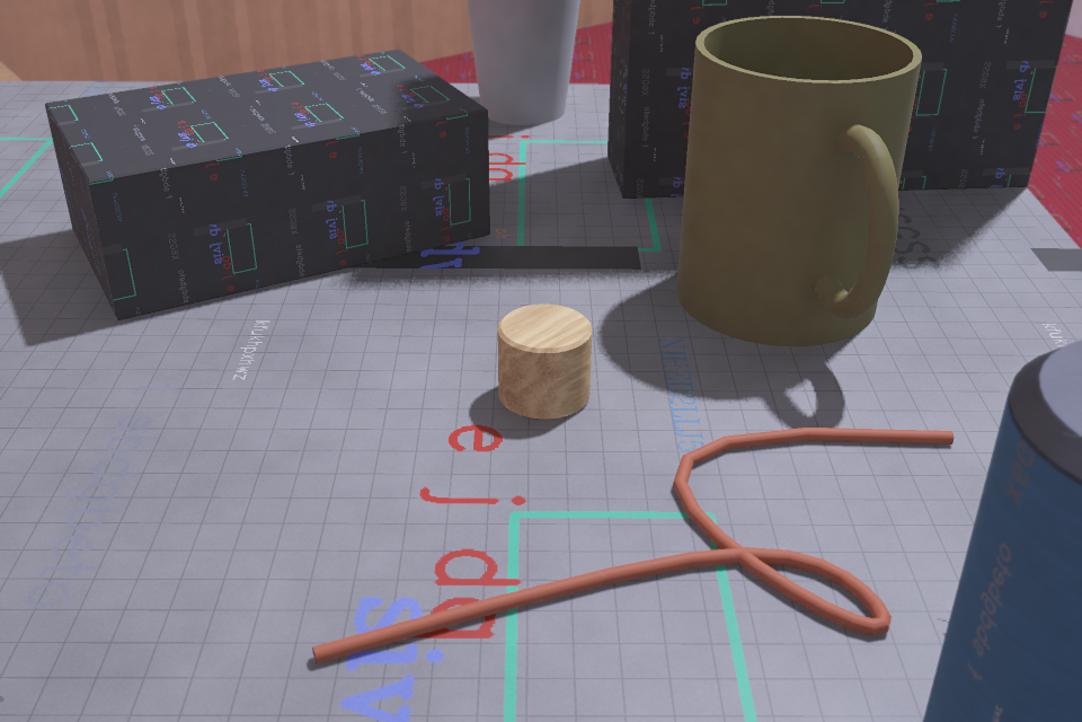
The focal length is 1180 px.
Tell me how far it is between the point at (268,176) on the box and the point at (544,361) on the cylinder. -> About 155 mm
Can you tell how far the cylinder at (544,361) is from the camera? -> About 408 mm
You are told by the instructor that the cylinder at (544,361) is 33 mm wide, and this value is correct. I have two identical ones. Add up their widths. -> 66 mm
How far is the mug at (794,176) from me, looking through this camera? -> About 434 mm
